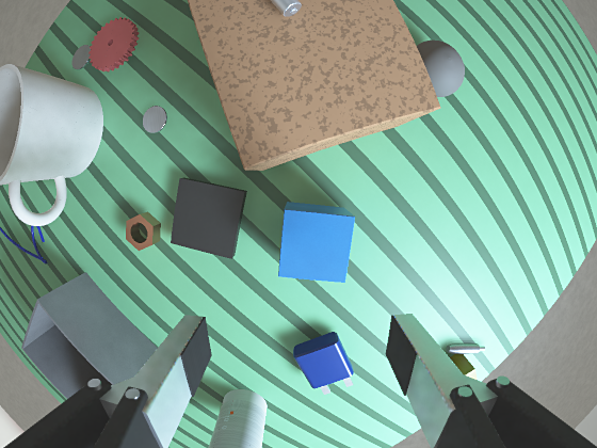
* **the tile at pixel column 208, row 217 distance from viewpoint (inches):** 7.6
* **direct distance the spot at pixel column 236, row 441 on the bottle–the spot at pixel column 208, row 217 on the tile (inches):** 7
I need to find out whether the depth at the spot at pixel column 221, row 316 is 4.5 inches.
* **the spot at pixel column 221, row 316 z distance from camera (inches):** 8.6
